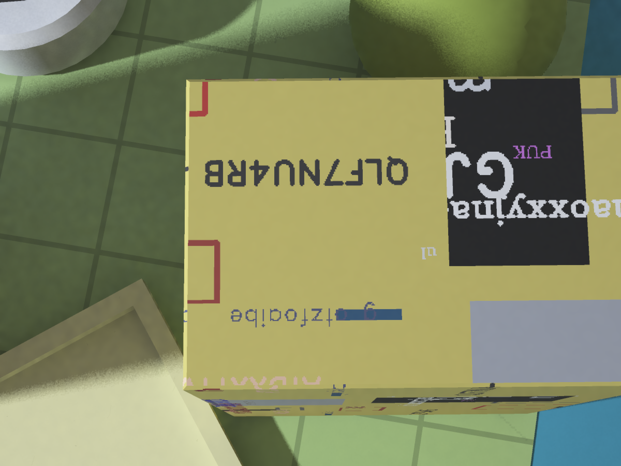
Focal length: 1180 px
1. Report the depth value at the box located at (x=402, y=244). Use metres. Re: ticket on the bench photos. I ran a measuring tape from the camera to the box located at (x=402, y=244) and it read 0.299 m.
0.299 m
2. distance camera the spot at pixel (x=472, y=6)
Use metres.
0.439 m
